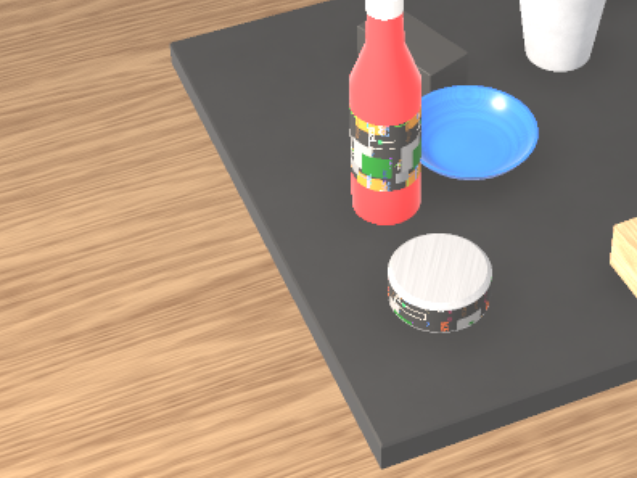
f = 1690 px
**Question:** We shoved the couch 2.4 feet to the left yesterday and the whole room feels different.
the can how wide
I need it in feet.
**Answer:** Around 0.3 feet

